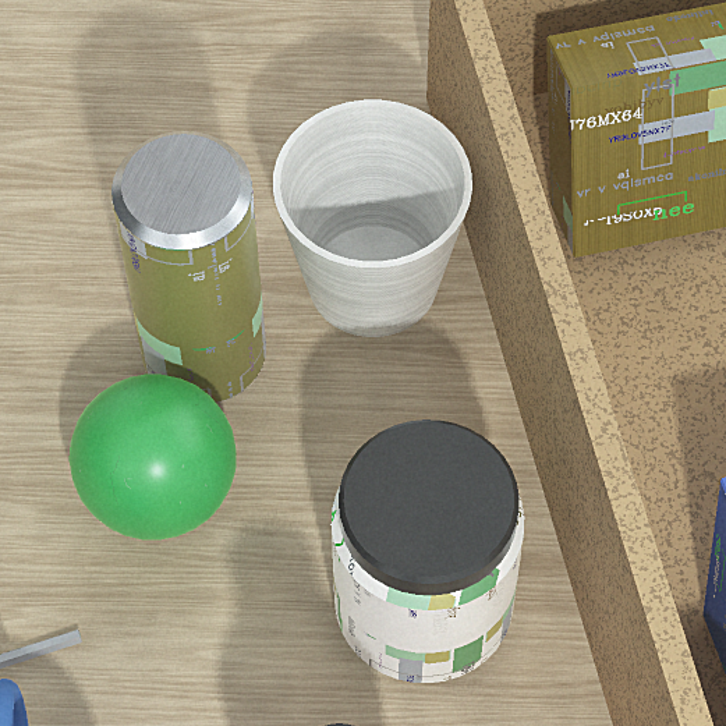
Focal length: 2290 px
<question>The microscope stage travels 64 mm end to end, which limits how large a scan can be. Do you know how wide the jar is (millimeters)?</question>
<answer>69 mm.</answer>
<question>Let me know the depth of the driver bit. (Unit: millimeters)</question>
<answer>912 mm.</answer>
